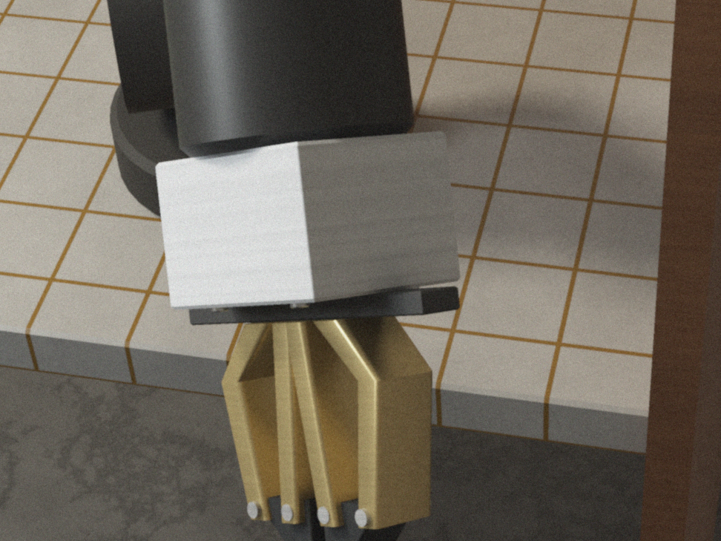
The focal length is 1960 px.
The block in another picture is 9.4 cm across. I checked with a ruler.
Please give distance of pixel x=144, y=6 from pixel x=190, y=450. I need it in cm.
119.1 cm.
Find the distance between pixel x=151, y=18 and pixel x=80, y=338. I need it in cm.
15.1 cm.
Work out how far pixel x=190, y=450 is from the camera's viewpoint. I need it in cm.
201.6 cm.
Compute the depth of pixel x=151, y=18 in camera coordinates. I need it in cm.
86.7 cm.
